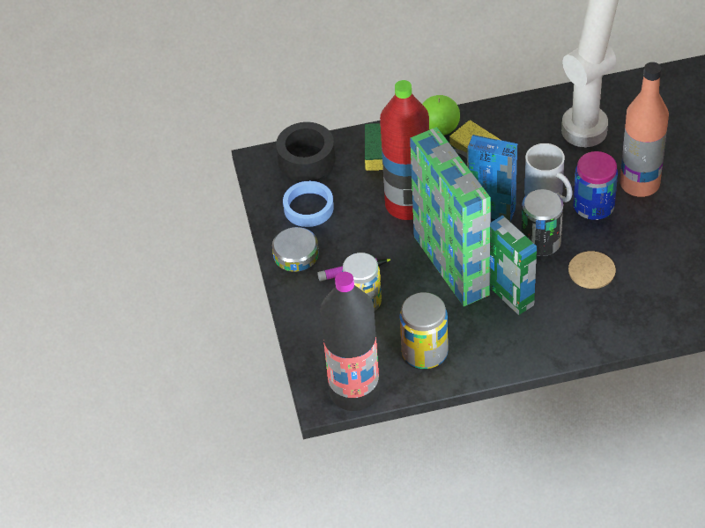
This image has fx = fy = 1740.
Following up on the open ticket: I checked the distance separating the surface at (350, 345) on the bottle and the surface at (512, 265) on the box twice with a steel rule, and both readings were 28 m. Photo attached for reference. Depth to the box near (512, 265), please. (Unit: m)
approx. 3.03 m
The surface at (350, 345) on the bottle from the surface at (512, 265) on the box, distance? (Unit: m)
28 m can't be right. It looks like about 0.36 m.
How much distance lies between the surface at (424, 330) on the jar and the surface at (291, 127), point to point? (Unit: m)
approx. 0.61 m
